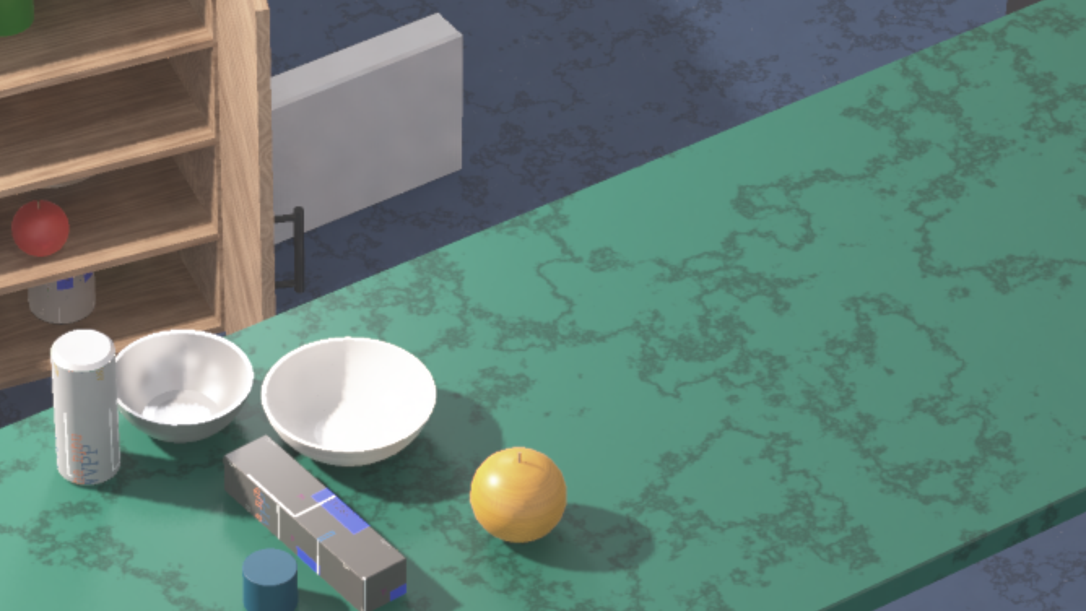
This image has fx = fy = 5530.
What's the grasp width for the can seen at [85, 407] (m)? 0.05 m or so.
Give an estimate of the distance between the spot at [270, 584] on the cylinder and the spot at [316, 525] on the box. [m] Somewhere around 0.08 m.
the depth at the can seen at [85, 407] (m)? The can seen at [85, 407] sits about 4.59 m away.
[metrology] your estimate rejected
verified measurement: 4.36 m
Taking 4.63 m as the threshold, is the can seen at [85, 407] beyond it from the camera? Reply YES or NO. NO
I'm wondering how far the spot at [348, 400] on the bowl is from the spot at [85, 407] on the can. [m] It comes to 0.24 m.
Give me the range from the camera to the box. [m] 4.33 m.
